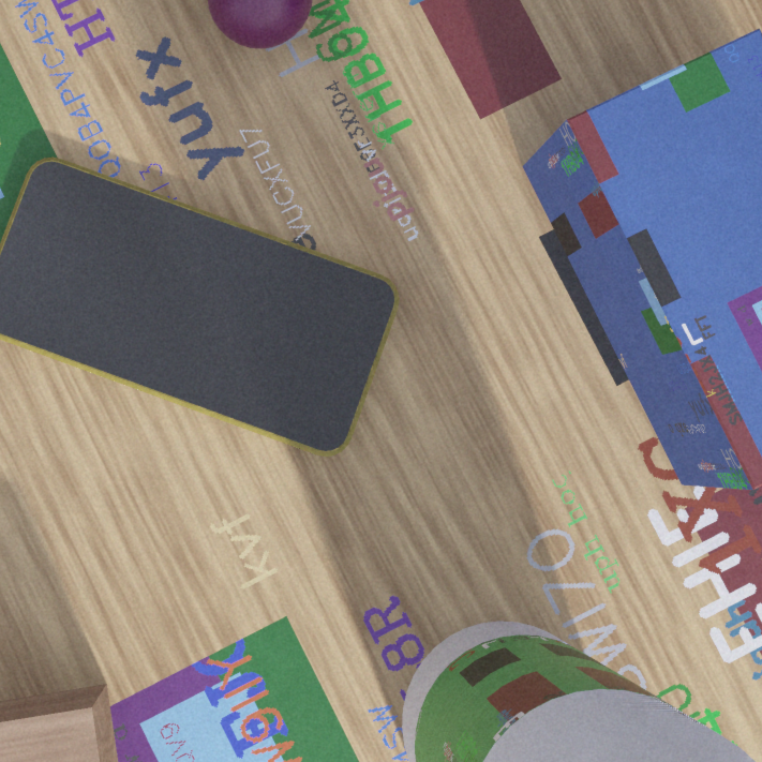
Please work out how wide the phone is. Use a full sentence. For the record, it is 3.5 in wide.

Edge to edge, the phone spans 3.5 in.

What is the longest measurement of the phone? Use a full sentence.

The longest visible dimension of the phone is 7.2 in.

